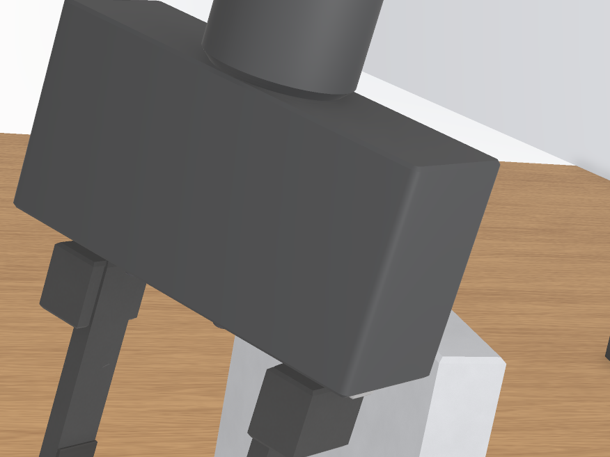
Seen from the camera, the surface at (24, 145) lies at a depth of 454.5 centimetres.
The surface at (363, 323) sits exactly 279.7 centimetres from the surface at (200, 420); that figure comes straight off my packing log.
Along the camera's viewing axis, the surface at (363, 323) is 46.1 centimetres out.
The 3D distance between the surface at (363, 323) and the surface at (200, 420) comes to 279.7 centimetres.
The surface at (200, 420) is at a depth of 323.4 centimetres.
